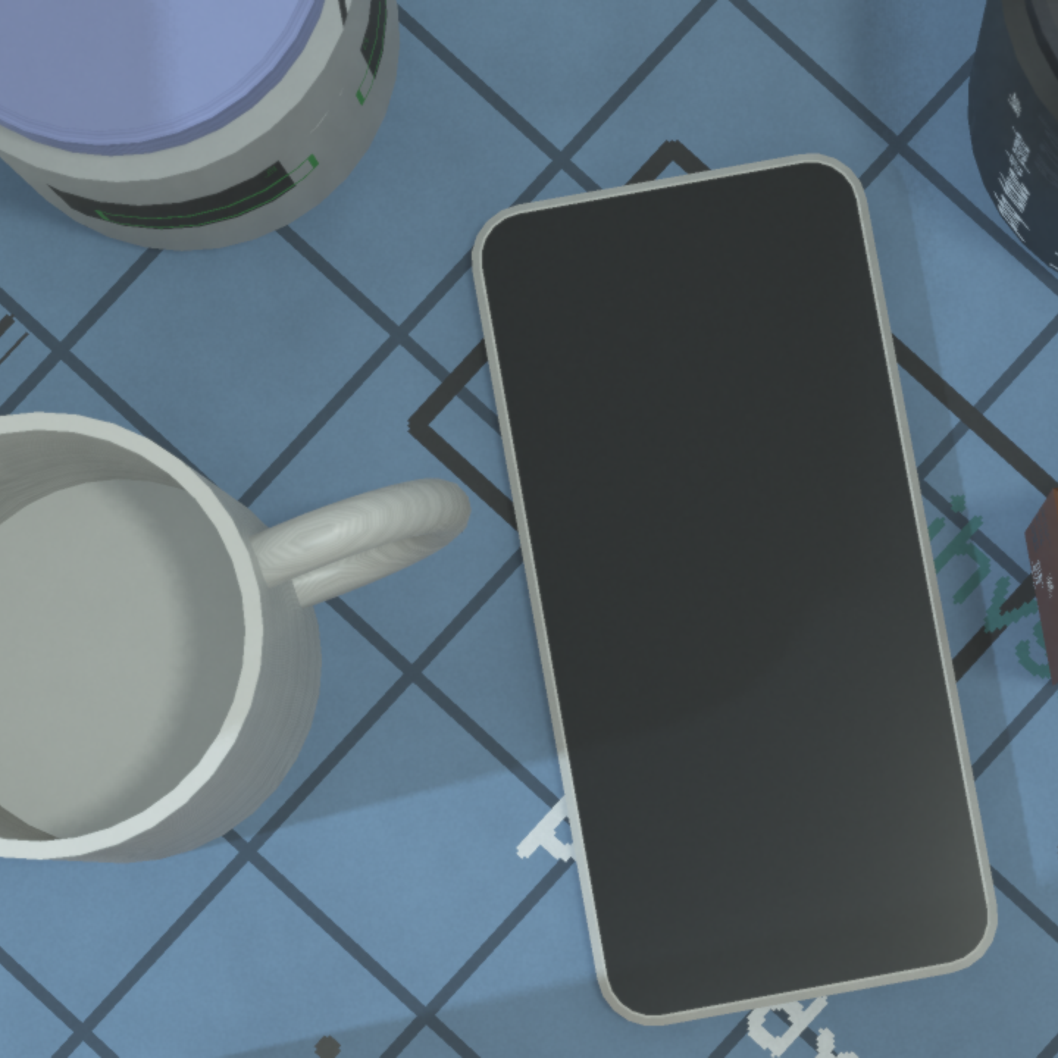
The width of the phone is 76mm.
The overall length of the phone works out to 158mm.
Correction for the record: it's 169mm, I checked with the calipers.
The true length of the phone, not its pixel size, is 169mm.
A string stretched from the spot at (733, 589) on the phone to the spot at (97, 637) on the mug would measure 130mm.
